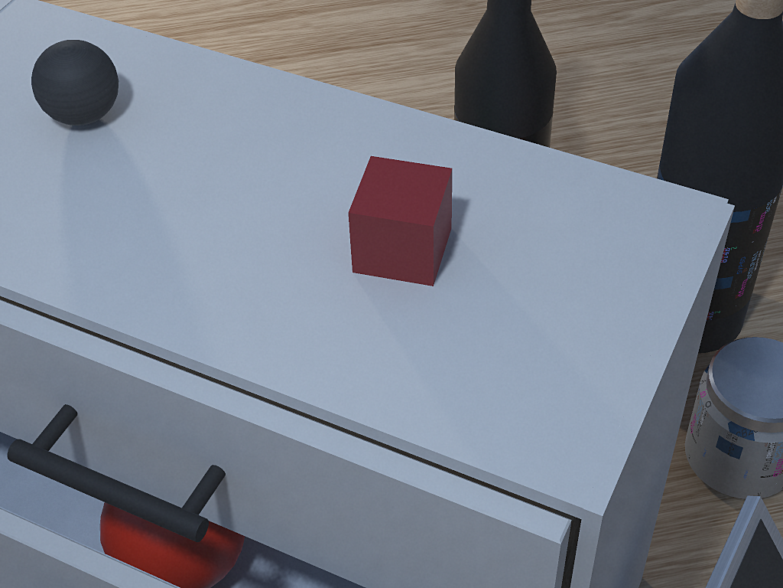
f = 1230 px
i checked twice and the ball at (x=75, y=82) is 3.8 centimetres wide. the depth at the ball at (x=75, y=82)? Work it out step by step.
Actual size ≈ 3.8 cm (as stated)
Opposite edges: (31, 82), (118, 82)
Size in the image = 118 - 31 = 87 px
Distance from the camera = focal length × actual size / size in the image = 1230 × 3.8 / 87 = 53.7 cm
